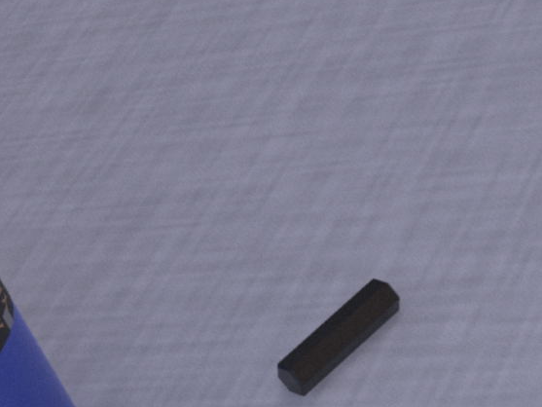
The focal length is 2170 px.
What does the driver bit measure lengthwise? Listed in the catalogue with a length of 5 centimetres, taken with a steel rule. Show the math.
True size ≈ 5.0 cm (from the question)
Answer: 5.0 cm
